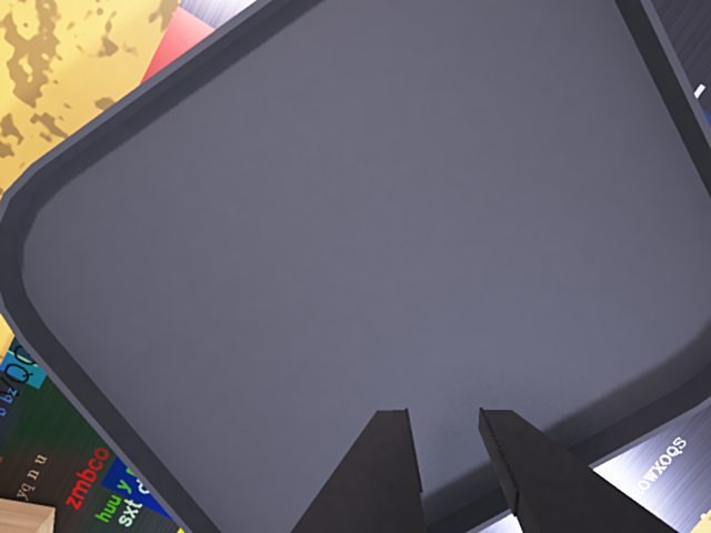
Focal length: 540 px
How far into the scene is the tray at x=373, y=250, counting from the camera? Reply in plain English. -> About 8.9 in.
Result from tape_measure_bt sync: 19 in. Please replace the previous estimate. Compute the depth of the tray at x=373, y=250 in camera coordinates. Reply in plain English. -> According to the information above, 19 in.
